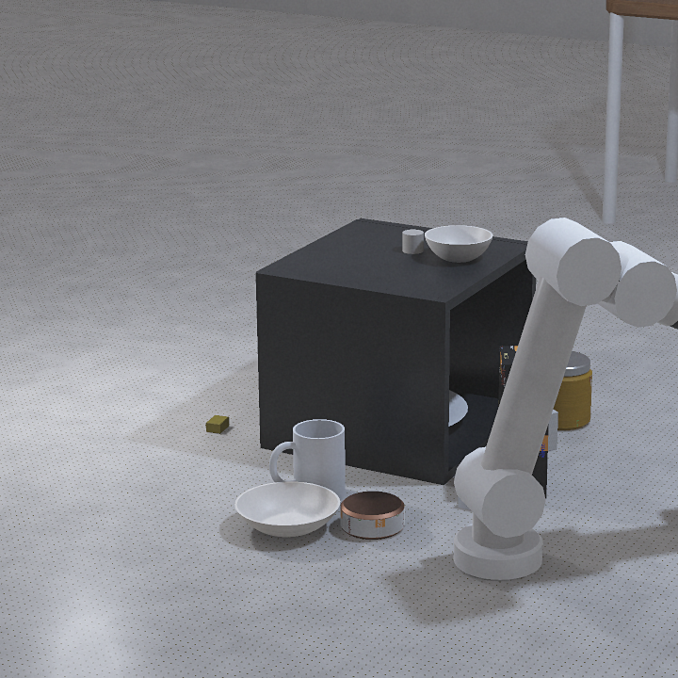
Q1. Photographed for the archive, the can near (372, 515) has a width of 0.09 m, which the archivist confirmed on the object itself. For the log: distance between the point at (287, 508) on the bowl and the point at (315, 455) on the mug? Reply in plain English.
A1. The straight-line distance between the point at (287, 508) on the bowl and the point at (315, 455) on the mug is 0.09 m.

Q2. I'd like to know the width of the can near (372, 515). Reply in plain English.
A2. The physical width of the can near (372, 515) comes out to 0.09 m.

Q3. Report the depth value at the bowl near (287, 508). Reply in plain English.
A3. In camera coordinates, the bowl near (287, 508) has a depth of 2.71 m.

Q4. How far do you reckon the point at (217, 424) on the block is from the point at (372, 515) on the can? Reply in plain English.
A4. Between the point at (217, 424) on the block and the point at (372, 515) on the can, the distance is 0.46 m.

